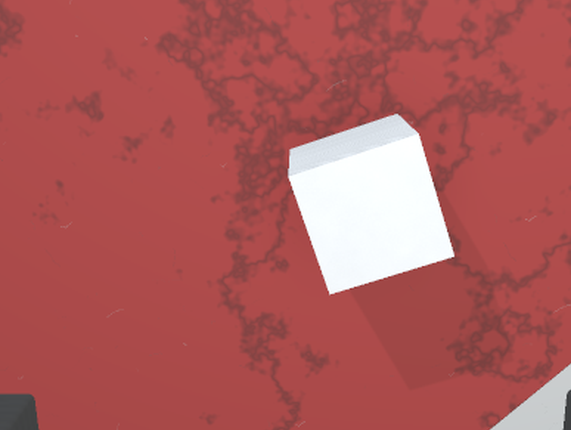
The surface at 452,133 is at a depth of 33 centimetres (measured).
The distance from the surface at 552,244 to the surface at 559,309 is 4 centimetres.
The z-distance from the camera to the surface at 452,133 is 33 centimetres.
